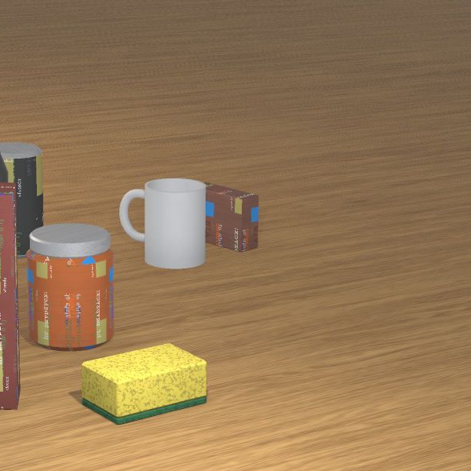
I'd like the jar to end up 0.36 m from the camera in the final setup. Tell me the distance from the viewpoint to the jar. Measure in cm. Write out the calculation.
Actual size: about 12.5 cm
Opposite edges: (70, 223), (70, 351)
Apparent size = 351 - 223 = 128 px
Focal length: about 1670 px
Distance = focal length * actual size / apparent size = 1670 * 12.5 / 128 = 163.1 cm
